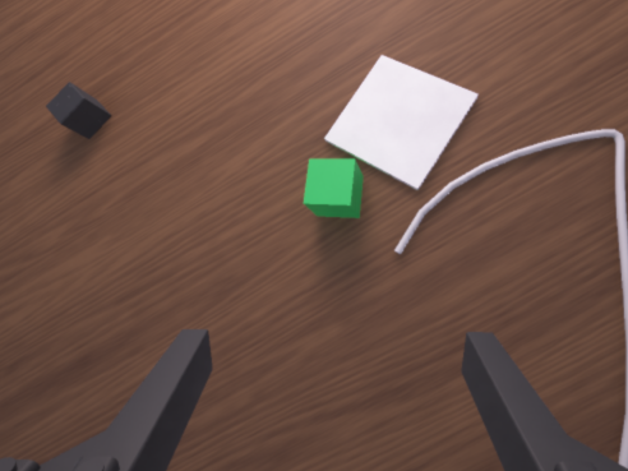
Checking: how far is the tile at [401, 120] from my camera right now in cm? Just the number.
29.5
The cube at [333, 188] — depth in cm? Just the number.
26.7
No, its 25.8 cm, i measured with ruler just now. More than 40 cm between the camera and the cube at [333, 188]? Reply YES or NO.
NO
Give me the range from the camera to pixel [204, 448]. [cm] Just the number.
28.2
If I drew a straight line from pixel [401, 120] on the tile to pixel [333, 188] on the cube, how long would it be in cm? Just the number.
8.5
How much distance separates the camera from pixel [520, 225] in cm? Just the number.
24.8
